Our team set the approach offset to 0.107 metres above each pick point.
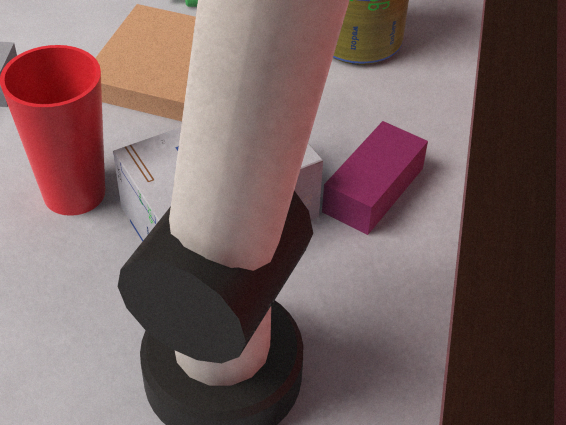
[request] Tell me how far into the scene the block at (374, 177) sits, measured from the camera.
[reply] Roughly 0.673 metres
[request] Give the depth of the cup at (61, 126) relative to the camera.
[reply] Roughly 0.607 metres
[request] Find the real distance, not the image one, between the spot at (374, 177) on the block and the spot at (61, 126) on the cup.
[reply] Roughly 0.225 metres
